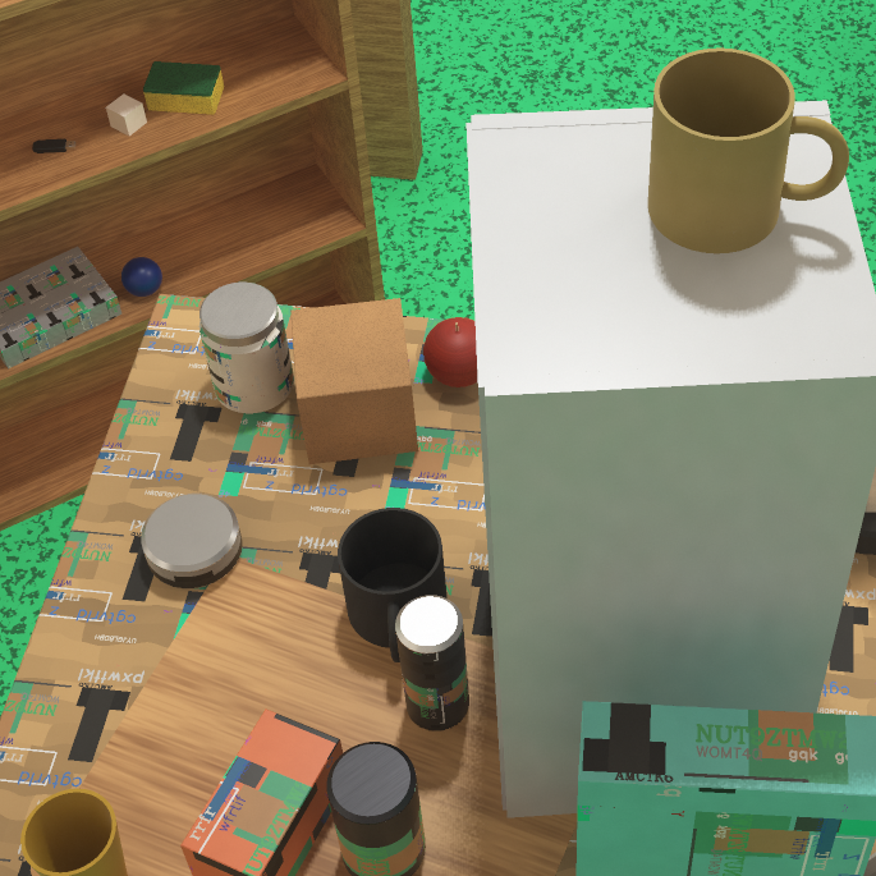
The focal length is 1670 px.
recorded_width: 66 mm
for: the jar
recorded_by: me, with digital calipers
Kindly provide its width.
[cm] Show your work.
True size ~ 6.6 cm (your figure)
So the width is 6.6 cm.
